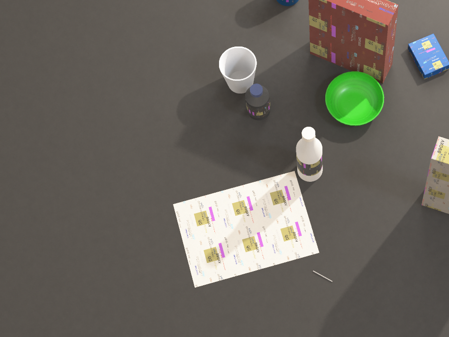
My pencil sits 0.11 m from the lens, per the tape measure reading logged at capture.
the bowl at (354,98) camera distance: 3.1 m.
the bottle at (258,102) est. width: 0.05 m.
